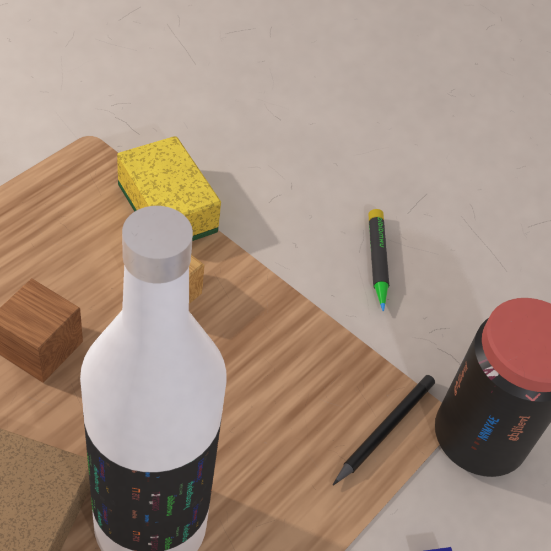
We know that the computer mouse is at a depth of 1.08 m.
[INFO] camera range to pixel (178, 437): 0.47 m.
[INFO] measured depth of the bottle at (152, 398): 0.46 m.
